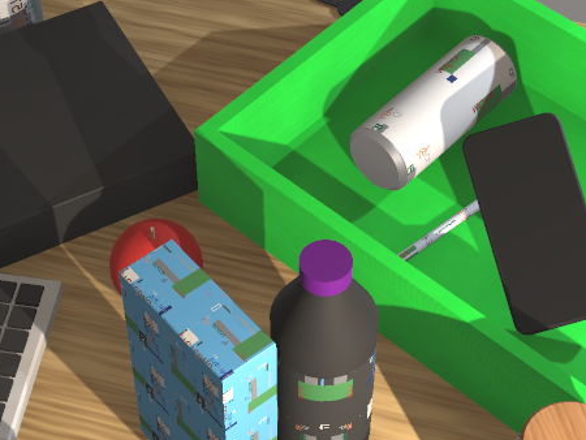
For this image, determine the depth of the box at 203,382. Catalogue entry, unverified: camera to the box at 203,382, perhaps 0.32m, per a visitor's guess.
0.838m.

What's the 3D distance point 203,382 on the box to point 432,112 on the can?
0.336m.

